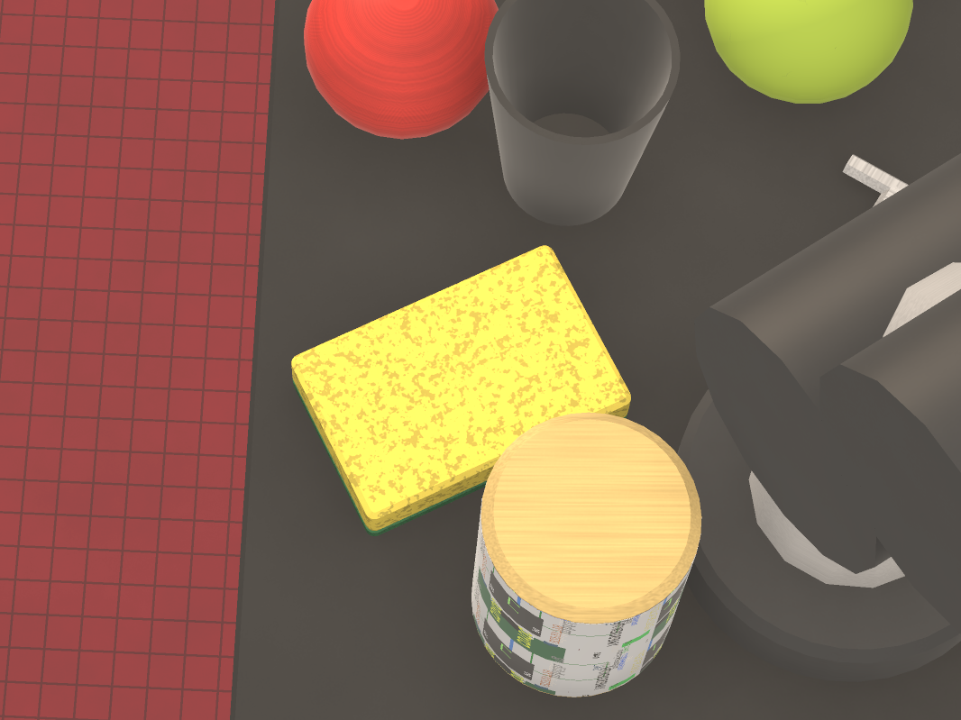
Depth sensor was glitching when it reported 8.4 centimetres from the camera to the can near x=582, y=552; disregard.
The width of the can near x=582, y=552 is 7.1 centimetres.
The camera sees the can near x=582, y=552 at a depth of 97.9 centimetres.
